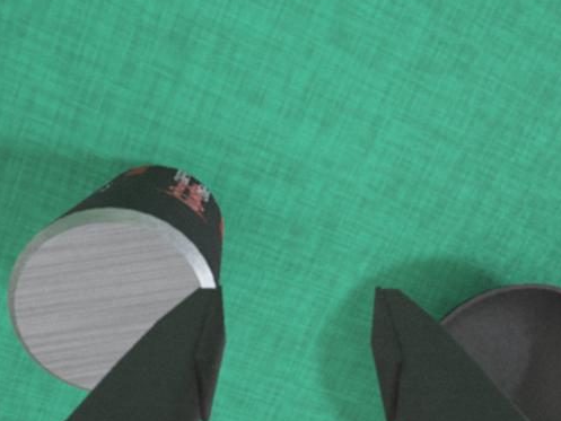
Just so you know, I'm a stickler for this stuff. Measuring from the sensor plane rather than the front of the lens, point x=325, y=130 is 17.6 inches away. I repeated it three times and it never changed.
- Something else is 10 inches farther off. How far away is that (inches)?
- 27.6 inches
